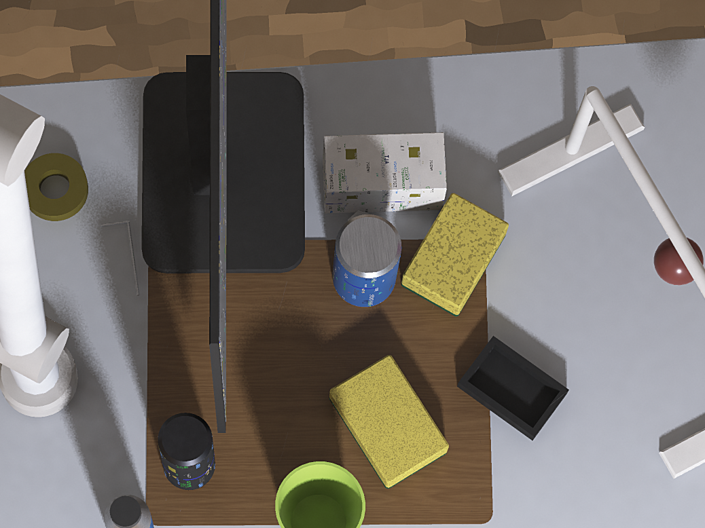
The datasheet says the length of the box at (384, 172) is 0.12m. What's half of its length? It works out to 0.06m.
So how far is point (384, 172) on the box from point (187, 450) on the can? I get 0.35m.
